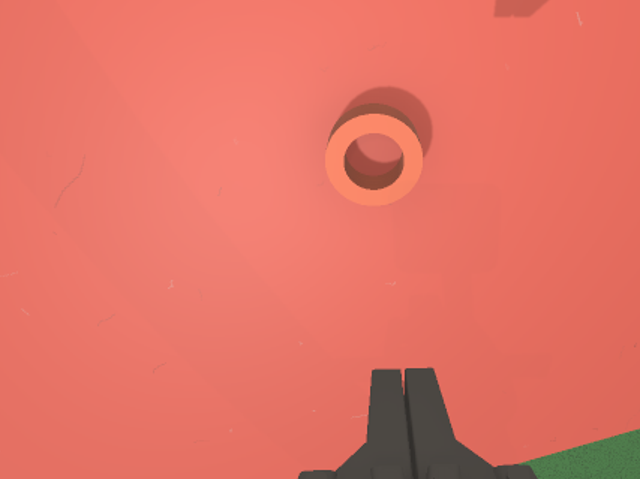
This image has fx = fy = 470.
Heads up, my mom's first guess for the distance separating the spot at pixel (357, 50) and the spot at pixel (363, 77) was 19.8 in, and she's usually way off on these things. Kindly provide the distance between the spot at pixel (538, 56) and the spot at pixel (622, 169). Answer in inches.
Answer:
Estimated: 3.4 in.
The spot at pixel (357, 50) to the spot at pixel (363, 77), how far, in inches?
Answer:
My estimate is 0.5 in.
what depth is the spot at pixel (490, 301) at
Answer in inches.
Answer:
About 12.3 in.
